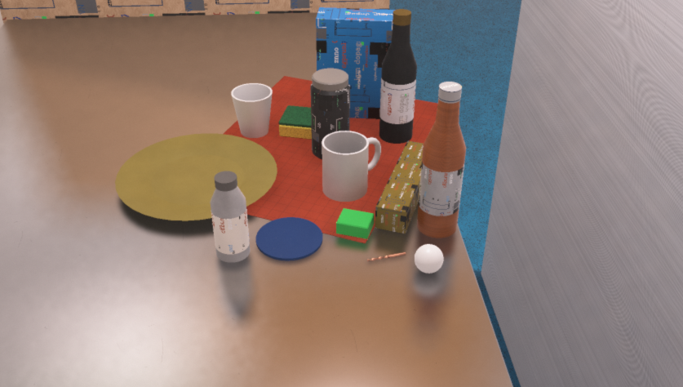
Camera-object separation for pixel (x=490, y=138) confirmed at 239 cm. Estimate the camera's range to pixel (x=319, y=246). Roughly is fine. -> 80 cm
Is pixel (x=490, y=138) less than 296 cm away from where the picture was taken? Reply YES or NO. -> YES
